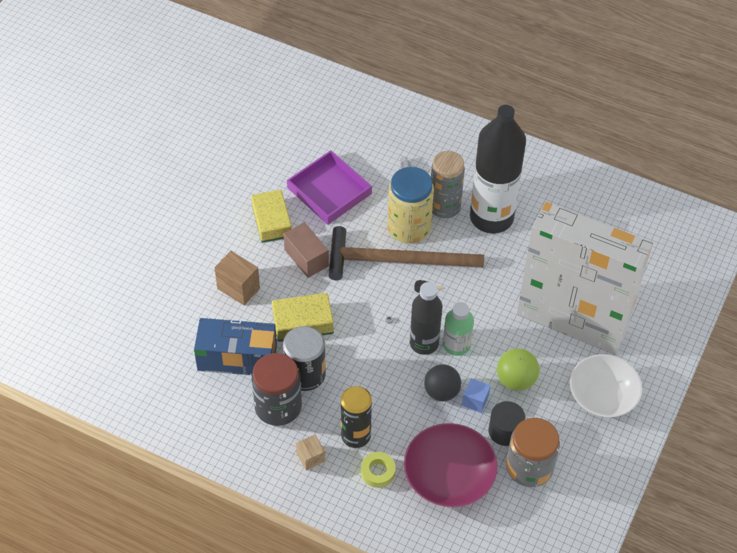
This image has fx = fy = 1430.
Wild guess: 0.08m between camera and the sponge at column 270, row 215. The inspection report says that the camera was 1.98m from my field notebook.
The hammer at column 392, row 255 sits 2.74m from the camera.
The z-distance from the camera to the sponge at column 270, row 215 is 2.77m.
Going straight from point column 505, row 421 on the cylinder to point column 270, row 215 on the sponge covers 0.63m.
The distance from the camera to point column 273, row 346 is 2.58m.
